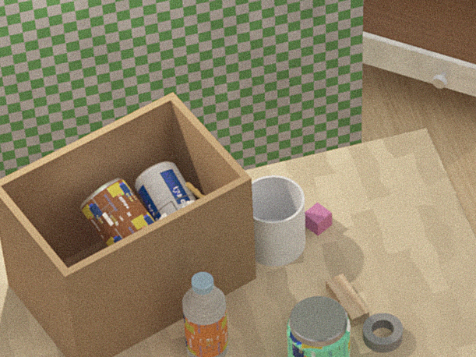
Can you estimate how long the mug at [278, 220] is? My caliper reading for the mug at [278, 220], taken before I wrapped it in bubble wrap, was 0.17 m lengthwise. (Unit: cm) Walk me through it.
True span ≈ 17.0 cm (given)
Answer: 17.0 cm
